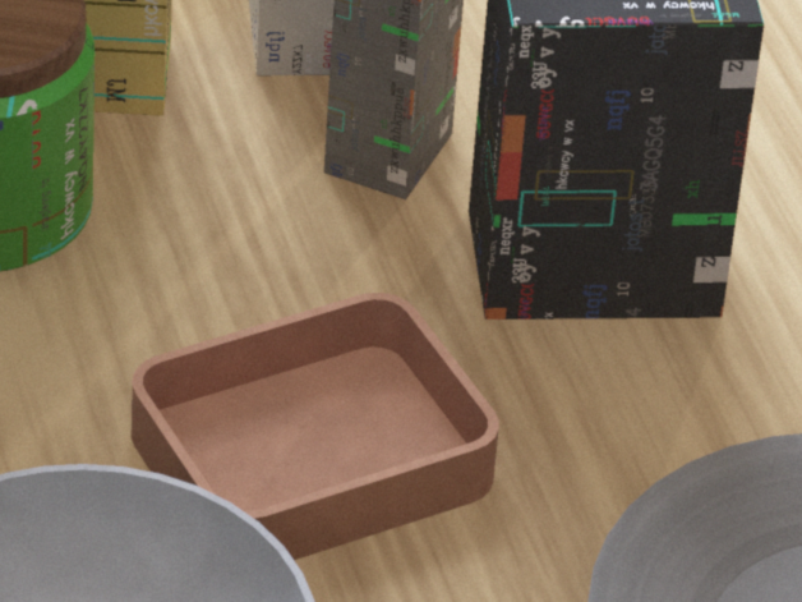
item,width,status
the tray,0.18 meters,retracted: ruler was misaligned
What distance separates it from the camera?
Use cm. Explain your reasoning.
Real size ≈ 12.3 cm
Endpoints: (167, 475), (472, 383)
Size in the image = √((472 - 167)² + (475 - 383)²) = 319 px
Focal length ≈ 3970 px
Depth = focal length · real size / size in the image = 3970 · 12.3 / 319 = 153.1 cm
